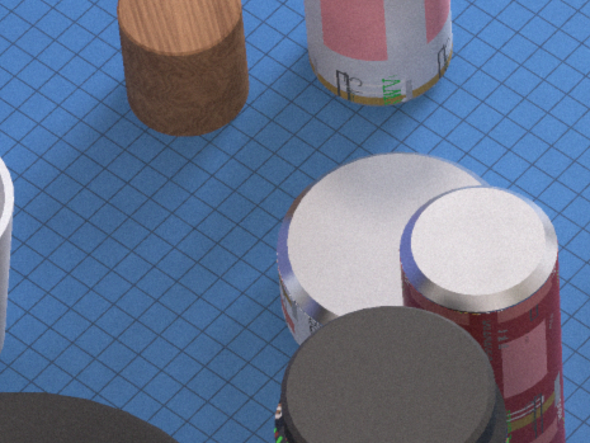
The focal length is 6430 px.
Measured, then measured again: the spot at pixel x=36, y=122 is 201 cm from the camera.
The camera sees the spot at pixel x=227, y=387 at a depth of 194 cm.
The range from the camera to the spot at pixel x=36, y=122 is 201 cm.
